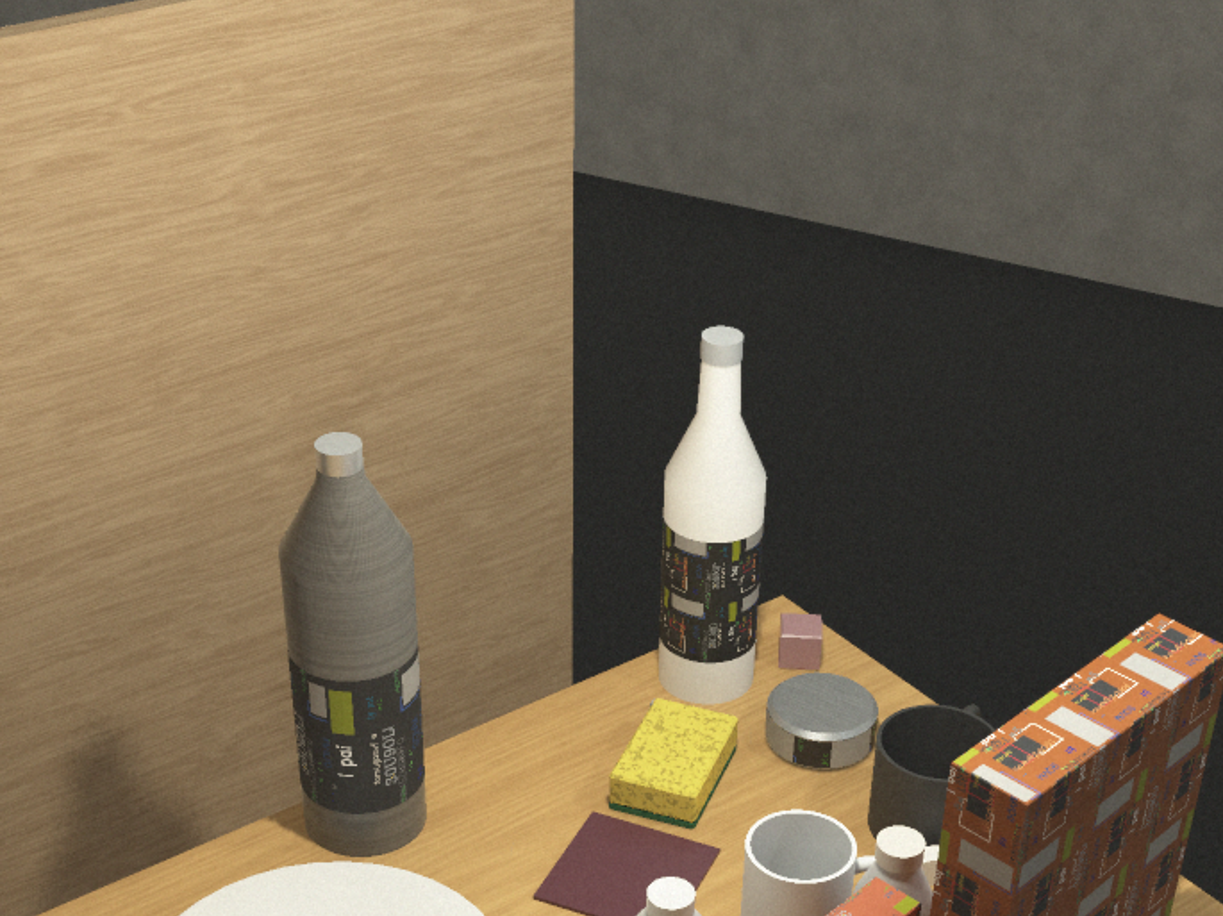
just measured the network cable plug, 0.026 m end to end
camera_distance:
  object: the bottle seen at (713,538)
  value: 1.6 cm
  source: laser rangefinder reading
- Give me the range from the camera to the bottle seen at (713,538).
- That 1.6 cm doesn't fit this picture. I'd estimate 1.55 m.
